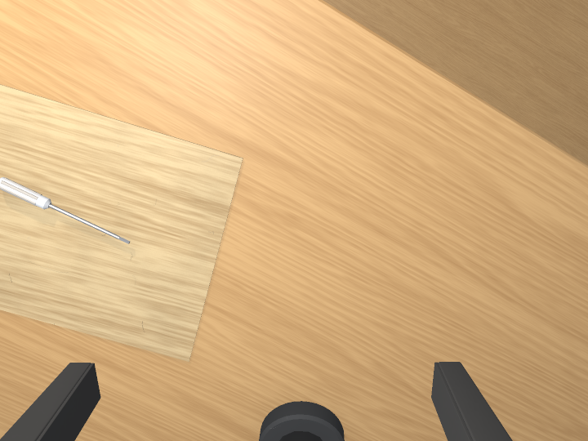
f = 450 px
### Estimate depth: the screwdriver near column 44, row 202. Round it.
16 inches

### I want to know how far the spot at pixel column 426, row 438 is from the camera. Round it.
19 inches

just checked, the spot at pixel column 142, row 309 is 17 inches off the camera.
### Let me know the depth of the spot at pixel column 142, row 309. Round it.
17 inches

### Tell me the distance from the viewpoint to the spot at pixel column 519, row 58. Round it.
44 inches

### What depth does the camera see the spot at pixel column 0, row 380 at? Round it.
18 inches

